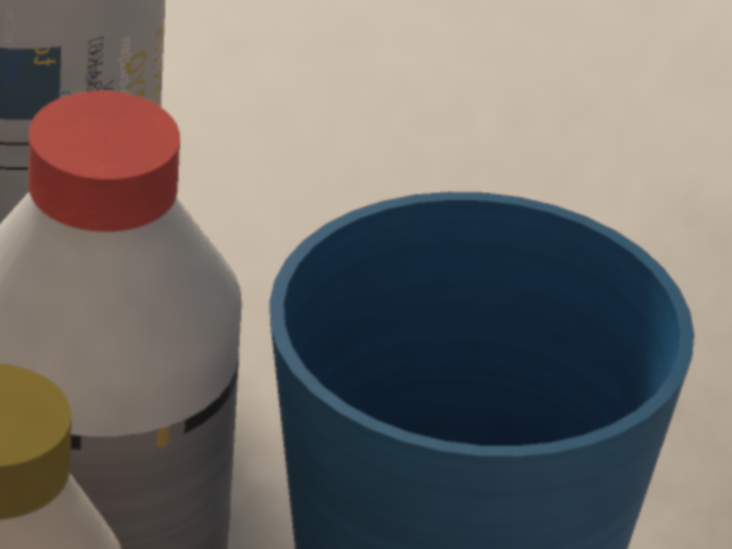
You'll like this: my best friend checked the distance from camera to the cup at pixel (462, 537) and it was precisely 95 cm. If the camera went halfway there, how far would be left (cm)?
47.5cm
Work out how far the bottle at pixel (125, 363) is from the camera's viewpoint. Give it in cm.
about 94.5cm
